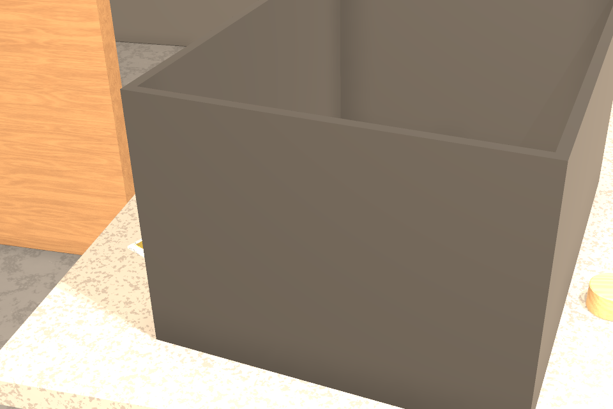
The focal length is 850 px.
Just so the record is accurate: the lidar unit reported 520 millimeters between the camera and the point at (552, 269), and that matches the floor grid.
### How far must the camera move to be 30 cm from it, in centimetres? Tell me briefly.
It works out to 22 cm.

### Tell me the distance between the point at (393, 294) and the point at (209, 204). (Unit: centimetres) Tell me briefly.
14.4 cm

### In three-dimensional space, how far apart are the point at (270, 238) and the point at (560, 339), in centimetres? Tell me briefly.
Straight line: 26.1 cm.

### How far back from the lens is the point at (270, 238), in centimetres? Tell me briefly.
59.3 cm from the camera.

